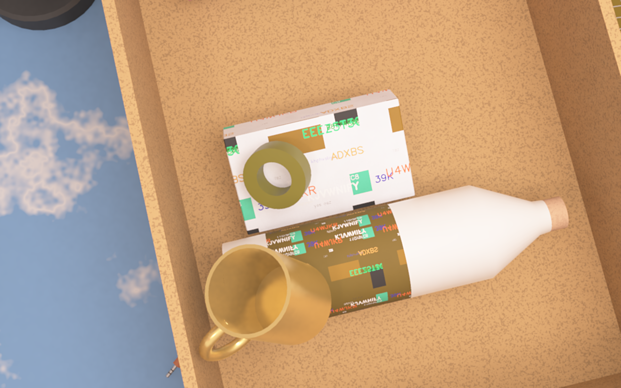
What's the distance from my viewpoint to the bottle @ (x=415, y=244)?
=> About 0.748 m from the camera.
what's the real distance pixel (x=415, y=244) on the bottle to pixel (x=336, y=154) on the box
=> ~0.111 m
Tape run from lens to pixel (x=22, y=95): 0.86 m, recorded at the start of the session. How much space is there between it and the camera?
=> The depth is 0.86 m.
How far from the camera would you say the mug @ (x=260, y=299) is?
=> 0.736 m from the camera.
